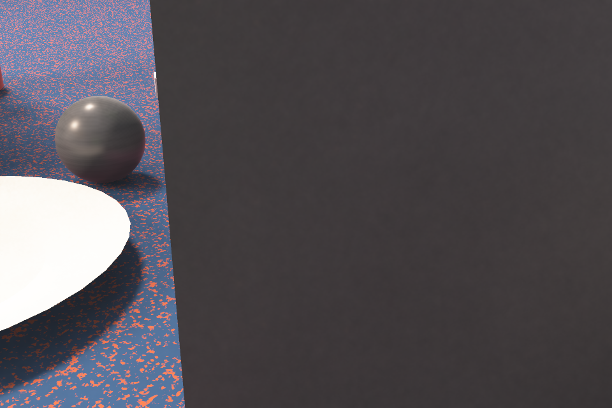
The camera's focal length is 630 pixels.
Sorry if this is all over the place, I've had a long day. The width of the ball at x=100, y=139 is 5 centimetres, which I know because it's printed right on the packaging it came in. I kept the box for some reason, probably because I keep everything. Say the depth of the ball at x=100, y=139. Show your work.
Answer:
True size = 5.0 cm (from the question)
Edge pixels: (68, 107), (131, 171)
Size in the image = sqrt((131 - 68)^2 + (171 - 107)^2) = 90 px
Distance from the camera = focal length * true size / size in the image = 630 * 5.0 / 90 = 35.0 cm
